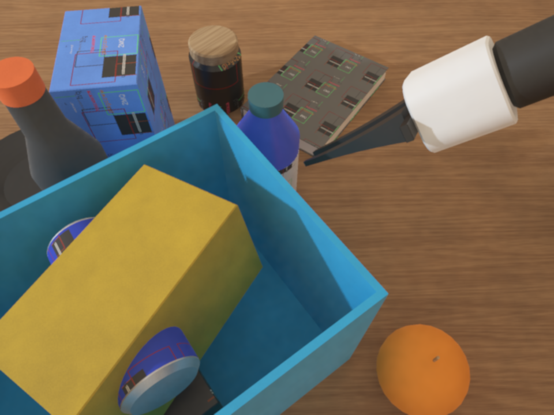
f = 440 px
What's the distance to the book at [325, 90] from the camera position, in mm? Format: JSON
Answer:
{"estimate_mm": 576}
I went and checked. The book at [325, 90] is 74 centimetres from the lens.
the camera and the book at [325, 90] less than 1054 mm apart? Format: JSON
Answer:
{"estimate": true}
